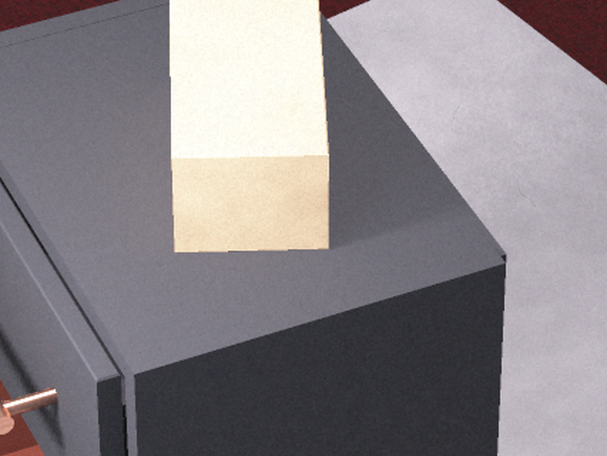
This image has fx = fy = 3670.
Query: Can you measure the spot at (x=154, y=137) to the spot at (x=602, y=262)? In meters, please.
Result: Approximately 0.62 m.
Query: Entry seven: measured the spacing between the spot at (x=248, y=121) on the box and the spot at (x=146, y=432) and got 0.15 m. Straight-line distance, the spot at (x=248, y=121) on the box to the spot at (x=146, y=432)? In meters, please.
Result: 0.15 m.
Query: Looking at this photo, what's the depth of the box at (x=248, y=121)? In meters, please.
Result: Approximately 1.68 m.
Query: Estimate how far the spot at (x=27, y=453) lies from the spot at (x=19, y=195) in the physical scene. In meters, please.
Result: Approximately 0.27 m.
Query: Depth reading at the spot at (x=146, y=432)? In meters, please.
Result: Approximately 1.66 m.
